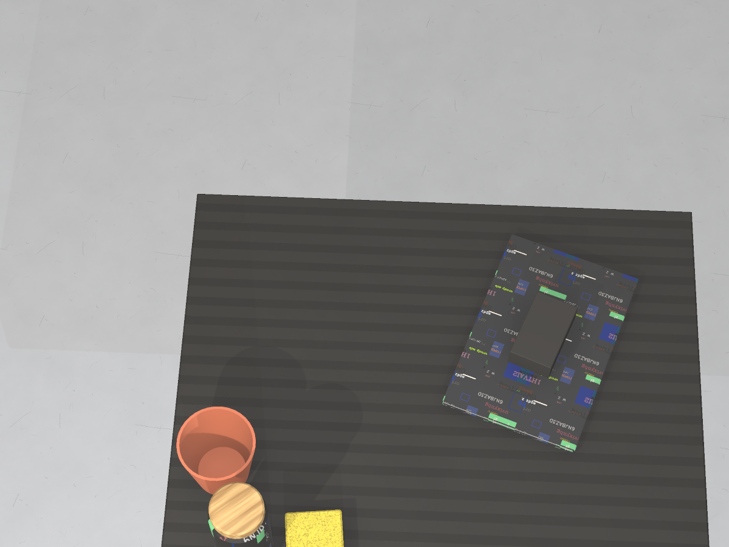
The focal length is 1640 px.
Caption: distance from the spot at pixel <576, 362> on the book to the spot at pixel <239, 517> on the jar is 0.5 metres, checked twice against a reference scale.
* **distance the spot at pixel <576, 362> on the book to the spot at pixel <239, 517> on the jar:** 0.5 metres
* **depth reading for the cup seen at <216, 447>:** 2 metres
